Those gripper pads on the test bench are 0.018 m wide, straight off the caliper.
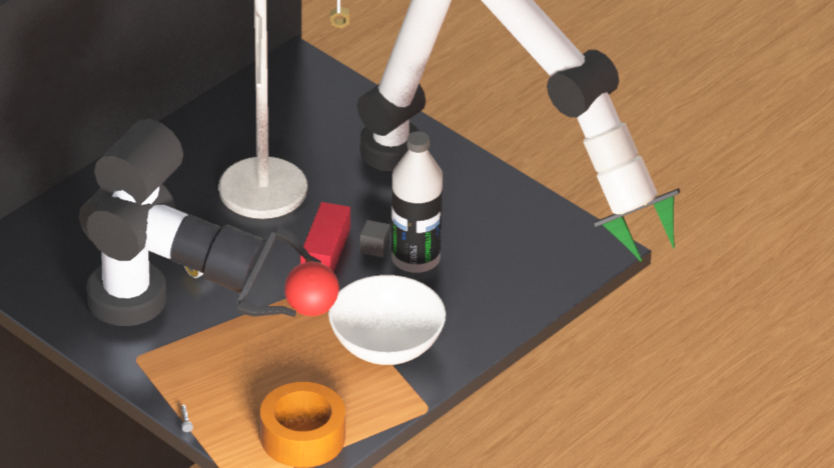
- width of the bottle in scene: 0.07 m
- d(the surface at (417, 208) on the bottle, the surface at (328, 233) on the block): 0.15 m
